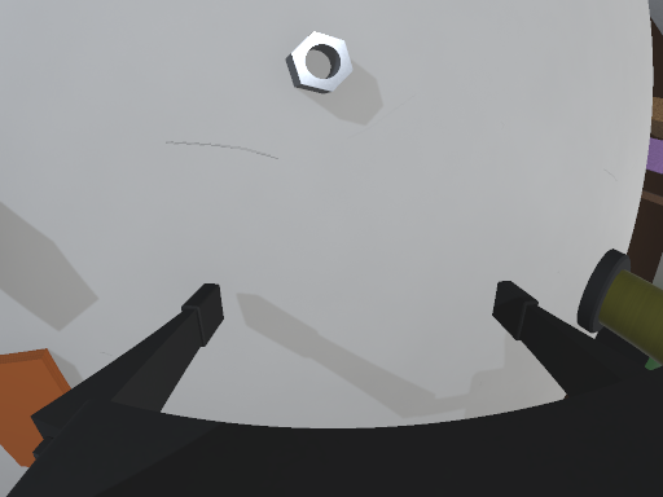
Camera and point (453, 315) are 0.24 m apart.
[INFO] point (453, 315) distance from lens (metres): 0.24
